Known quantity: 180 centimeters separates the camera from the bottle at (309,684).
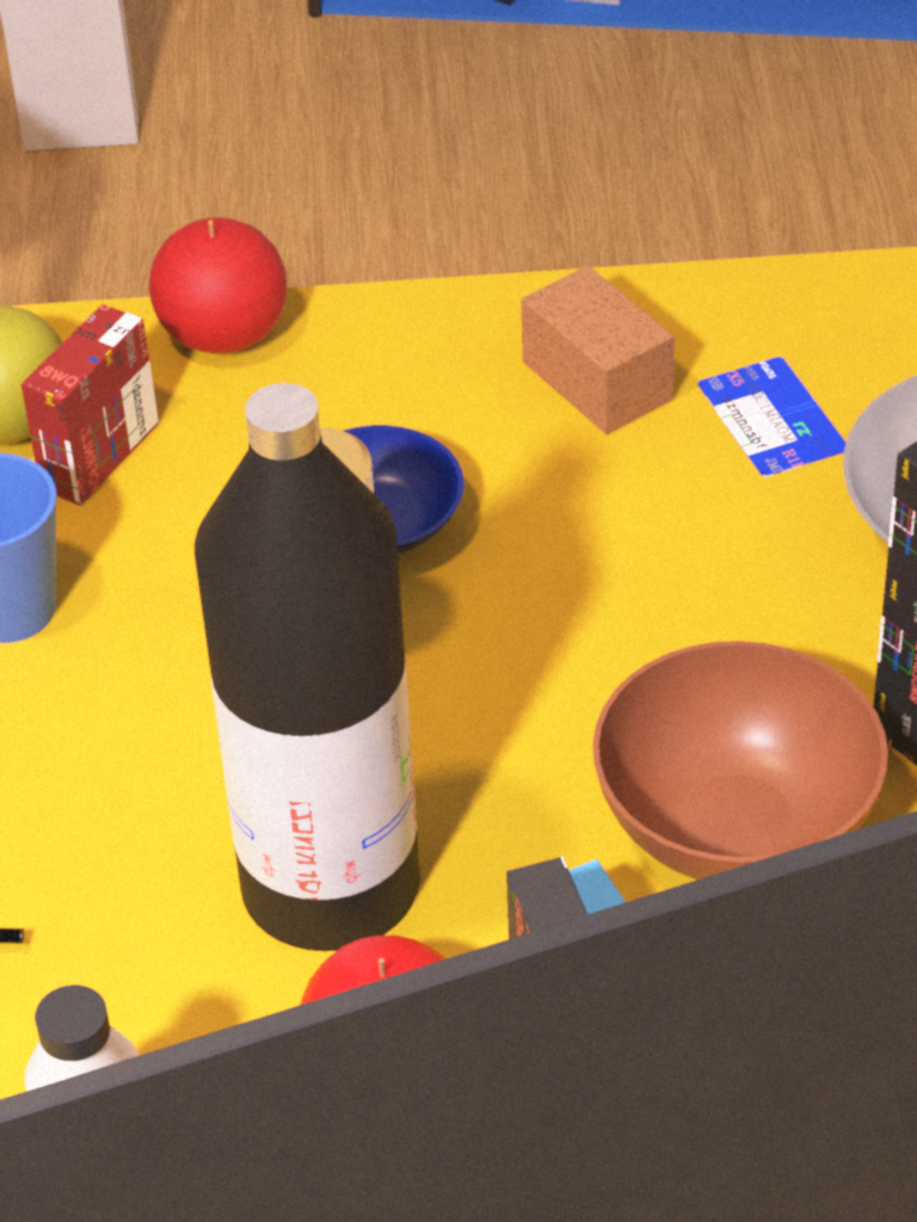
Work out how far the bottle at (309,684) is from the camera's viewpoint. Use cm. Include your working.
Depth ~ 180.0 cm (as stated)
There's nothing to calculate: the depth is 180.0 cm.
